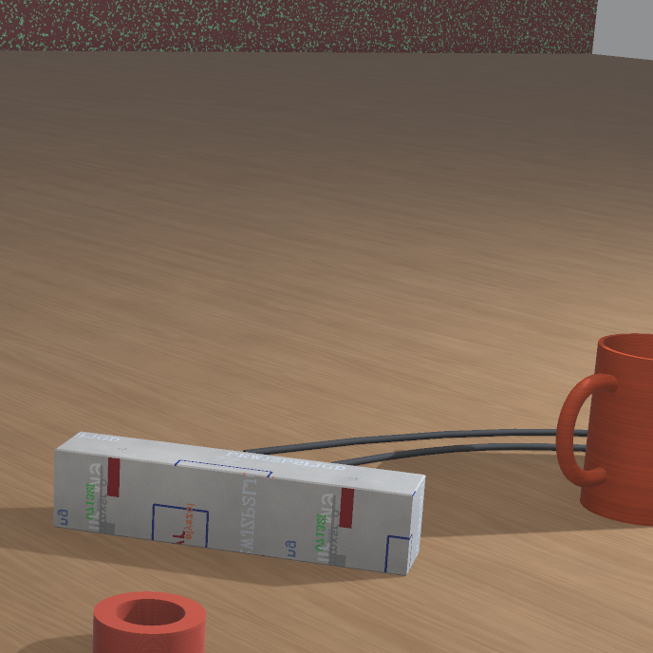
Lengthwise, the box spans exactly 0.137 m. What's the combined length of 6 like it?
0.822 m
